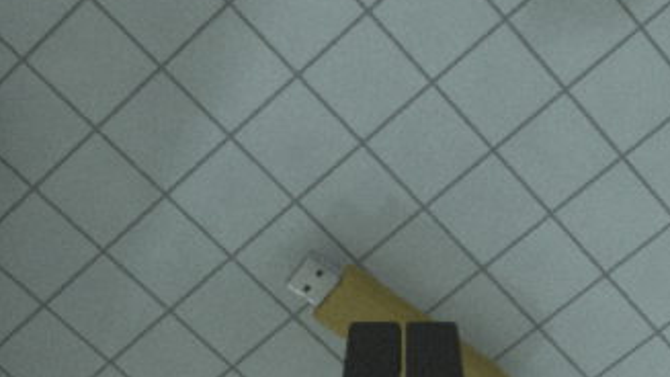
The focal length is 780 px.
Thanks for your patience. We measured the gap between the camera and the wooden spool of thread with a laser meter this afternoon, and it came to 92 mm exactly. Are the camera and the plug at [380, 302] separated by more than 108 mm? yes
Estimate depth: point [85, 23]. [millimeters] about 127 mm
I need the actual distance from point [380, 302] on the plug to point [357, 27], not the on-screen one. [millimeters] about 46 mm
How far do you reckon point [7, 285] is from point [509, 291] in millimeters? about 88 mm
